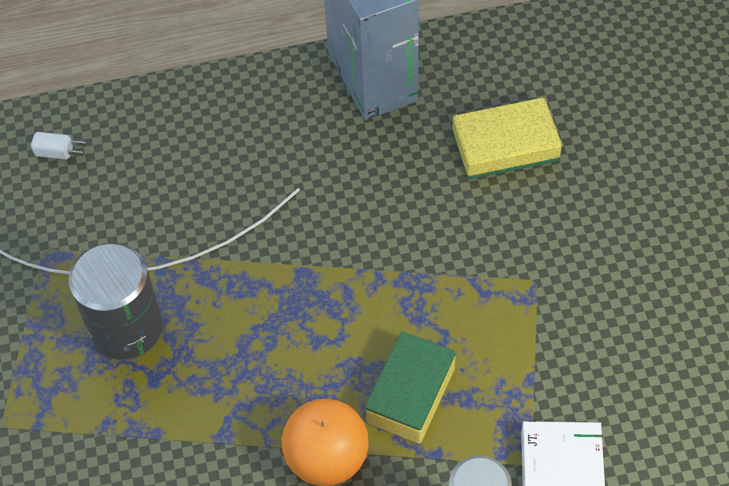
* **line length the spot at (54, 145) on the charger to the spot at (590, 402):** 0.63 meters.
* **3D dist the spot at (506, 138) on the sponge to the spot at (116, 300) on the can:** 0.45 meters.
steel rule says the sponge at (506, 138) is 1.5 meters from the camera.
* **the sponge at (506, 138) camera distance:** 1.5 meters.
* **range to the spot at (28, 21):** 2.72 meters.
